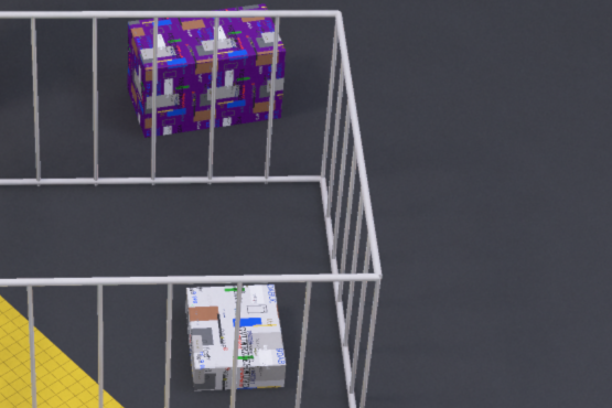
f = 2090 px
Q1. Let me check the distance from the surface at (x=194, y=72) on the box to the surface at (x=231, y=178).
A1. 0.3 feet

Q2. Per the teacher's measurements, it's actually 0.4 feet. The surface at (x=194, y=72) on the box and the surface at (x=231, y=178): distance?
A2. 0.4 feet

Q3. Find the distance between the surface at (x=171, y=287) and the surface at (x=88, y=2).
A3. 2.4 feet

